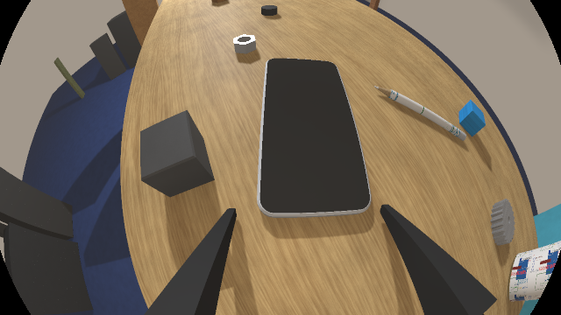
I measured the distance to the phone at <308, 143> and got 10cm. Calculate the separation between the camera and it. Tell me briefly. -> 10cm from the camera.
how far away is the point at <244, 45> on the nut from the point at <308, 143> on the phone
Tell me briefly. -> 11.2cm
